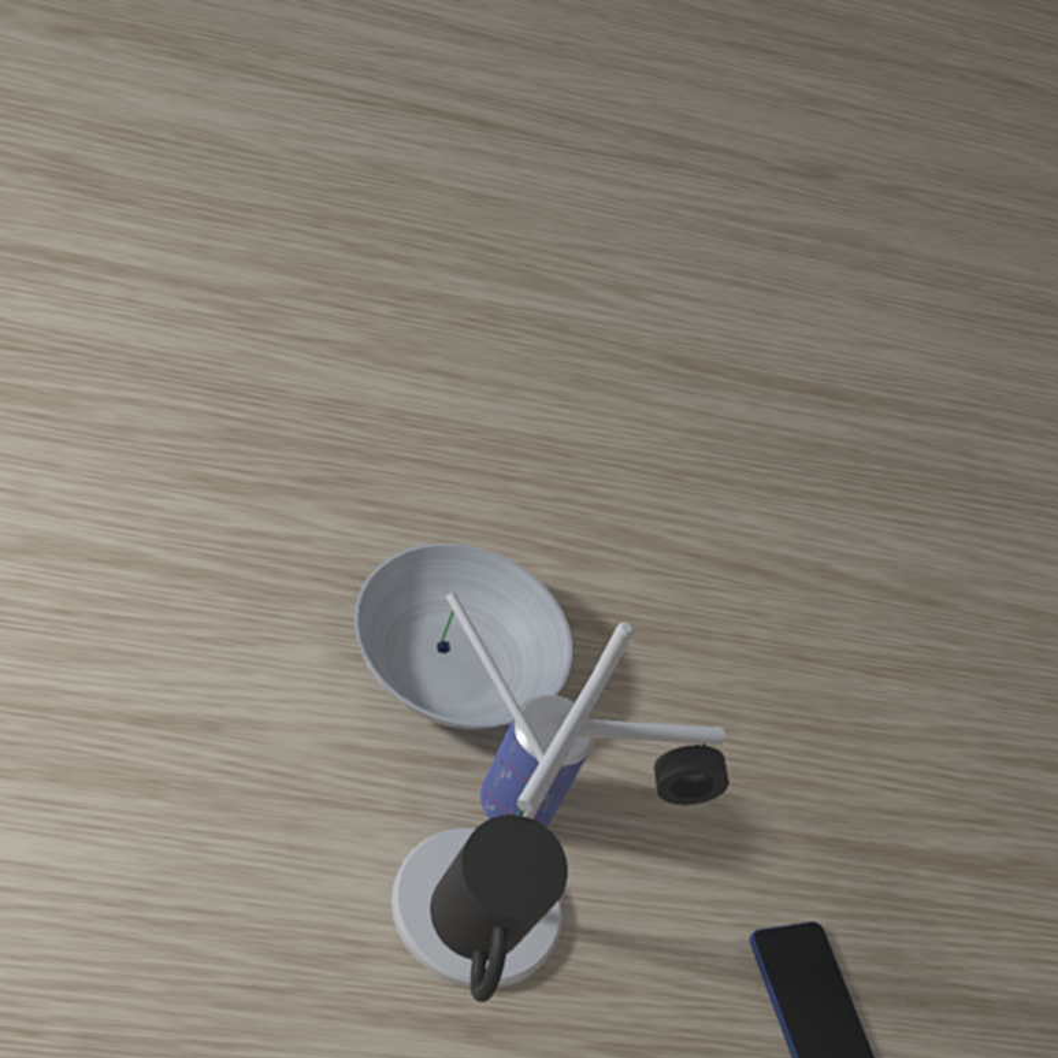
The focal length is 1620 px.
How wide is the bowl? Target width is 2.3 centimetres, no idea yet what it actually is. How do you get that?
Distance ≈ 141.7 cm
Edges: (356, 635), (570, 635)
Apparent size = 570 - 356 = 214 px
Physical size = distance · apparent size / focal length = 141.7 · 214 / 1620 = 18.7 cm
